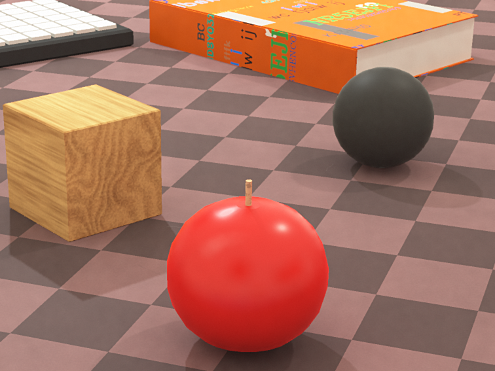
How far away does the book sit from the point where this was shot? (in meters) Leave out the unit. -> 0.816
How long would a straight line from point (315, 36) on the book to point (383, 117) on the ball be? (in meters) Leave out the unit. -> 0.192
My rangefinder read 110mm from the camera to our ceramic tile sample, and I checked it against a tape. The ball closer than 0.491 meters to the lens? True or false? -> False
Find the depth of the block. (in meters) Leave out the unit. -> 0.568
